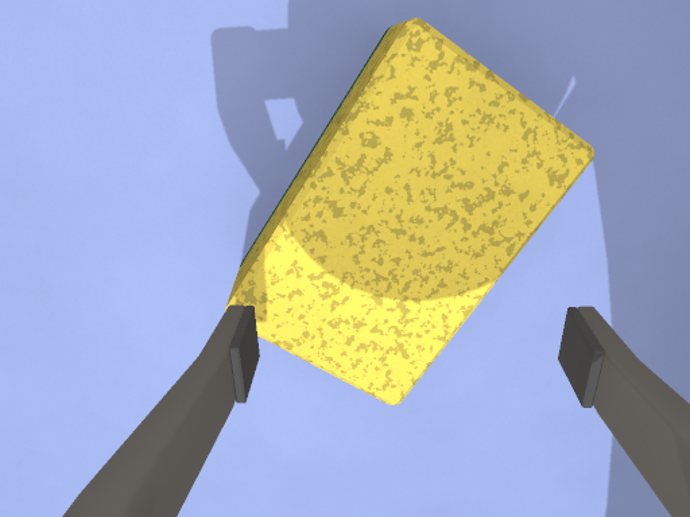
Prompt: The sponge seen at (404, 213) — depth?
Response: 14.9 cm

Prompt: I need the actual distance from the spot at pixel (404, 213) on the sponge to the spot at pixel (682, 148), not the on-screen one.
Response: 11.2 cm

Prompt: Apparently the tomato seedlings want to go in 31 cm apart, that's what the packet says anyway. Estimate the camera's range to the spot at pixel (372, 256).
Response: 15.2 cm

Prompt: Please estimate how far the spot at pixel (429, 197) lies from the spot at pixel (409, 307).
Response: 3.4 cm

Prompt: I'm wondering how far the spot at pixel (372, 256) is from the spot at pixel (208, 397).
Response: 6.1 cm

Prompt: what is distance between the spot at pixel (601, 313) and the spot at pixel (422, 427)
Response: 8.5 cm

